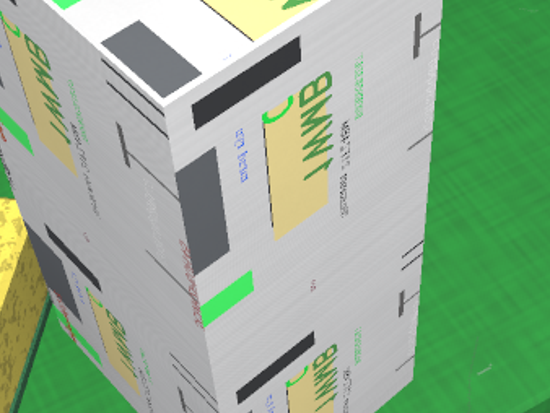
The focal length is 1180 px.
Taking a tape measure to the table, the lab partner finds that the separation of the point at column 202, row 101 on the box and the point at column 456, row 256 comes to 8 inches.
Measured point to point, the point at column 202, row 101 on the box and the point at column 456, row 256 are 8 inches apart.
